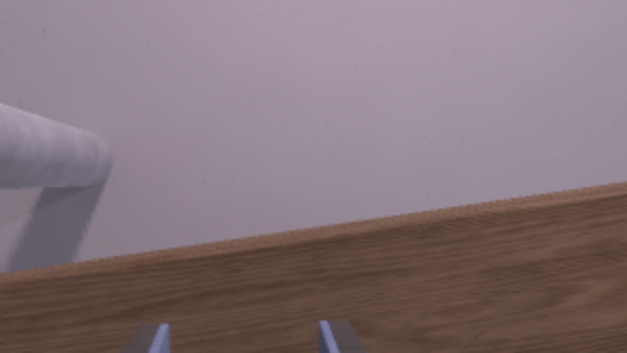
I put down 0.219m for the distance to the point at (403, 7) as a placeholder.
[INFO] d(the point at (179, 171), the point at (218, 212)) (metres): 0.096
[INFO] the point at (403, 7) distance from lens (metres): 0.913
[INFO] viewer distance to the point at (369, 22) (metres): 0.903
